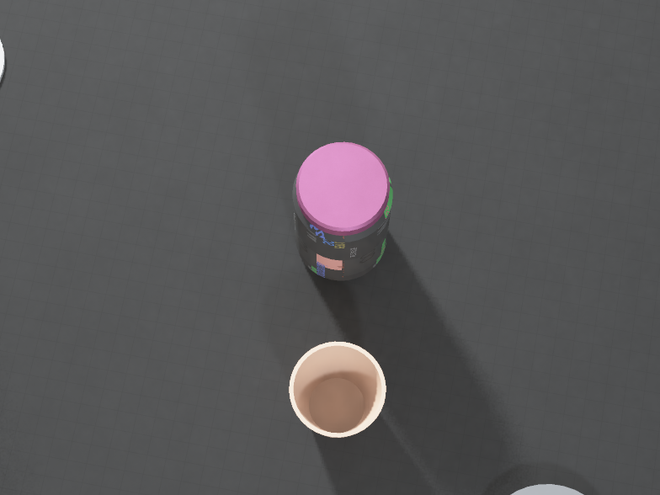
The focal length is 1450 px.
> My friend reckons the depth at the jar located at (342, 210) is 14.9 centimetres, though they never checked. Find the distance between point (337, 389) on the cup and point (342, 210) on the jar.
16.7 centimetres.
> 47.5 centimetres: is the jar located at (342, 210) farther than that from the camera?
Yes.
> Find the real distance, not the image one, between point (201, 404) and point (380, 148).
25.1 centimetres.
